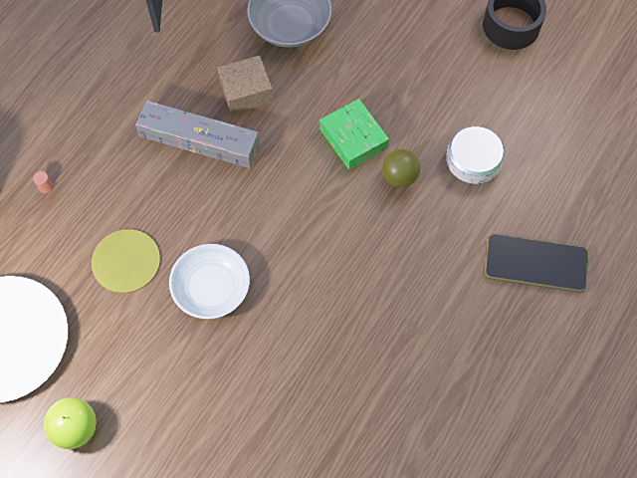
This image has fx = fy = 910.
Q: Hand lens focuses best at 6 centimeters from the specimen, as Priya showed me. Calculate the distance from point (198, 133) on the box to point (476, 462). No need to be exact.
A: I'd say 62 centimeters.
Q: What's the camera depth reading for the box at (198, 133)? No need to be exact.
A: Depth: 137 centimeters.
